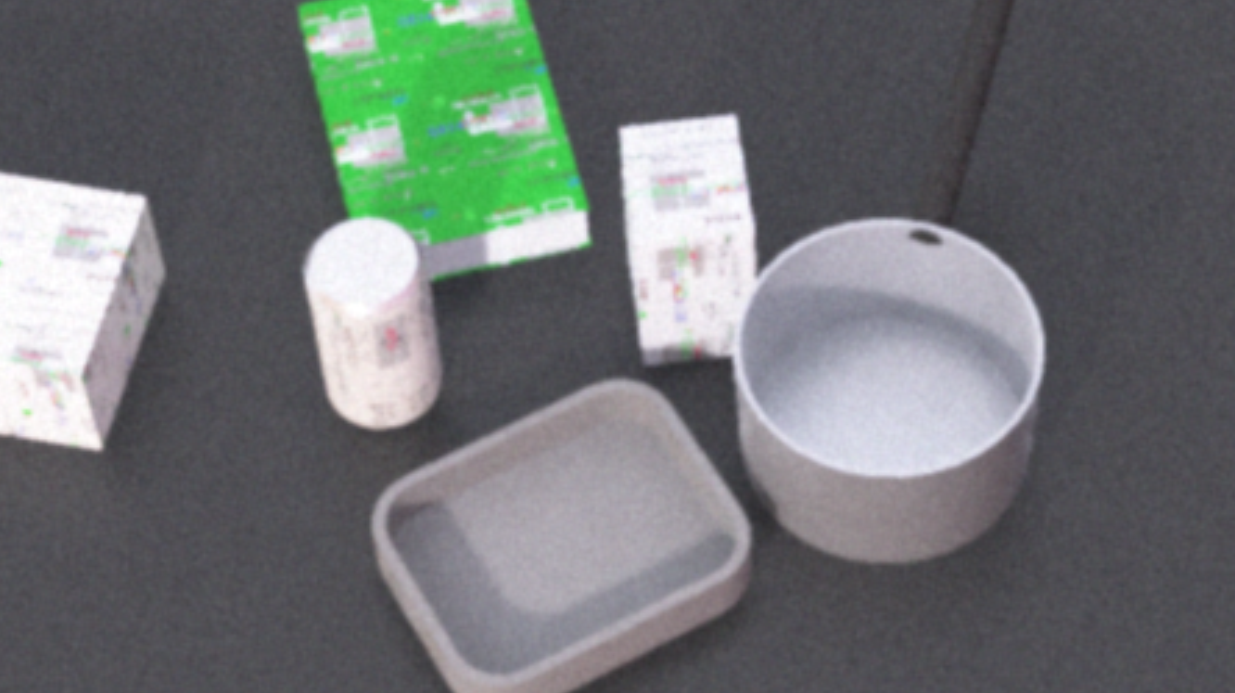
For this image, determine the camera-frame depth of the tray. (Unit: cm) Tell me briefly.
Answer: Roughly 203 cm from the viewpoint.
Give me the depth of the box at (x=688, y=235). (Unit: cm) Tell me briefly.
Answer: 200 cm from the camera.
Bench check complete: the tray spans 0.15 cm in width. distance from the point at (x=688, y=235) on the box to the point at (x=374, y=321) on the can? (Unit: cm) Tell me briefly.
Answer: I'd say 18 cm.
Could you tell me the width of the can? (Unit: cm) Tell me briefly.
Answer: 6 cm
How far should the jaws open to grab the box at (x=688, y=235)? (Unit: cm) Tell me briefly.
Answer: It's about 7 cm across.
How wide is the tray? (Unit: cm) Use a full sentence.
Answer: Roughly 19 cm. The 0.15 cm figure must have the wrong number or unit.
